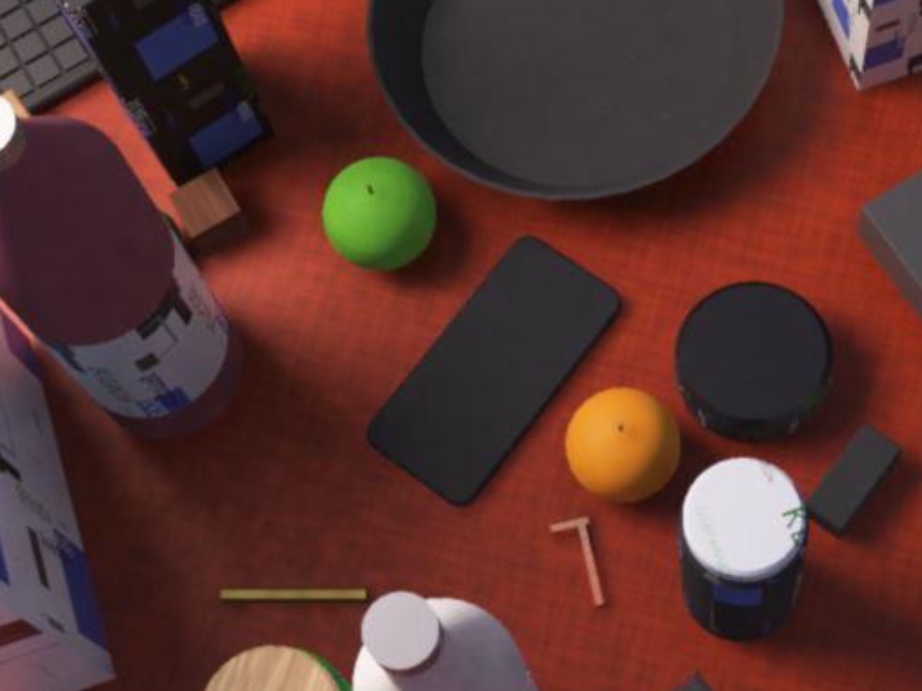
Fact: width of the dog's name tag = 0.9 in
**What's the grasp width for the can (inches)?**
3.3

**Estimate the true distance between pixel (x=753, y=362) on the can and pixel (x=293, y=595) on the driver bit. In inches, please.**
11

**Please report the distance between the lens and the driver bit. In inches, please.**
41.9

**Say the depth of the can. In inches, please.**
41.4

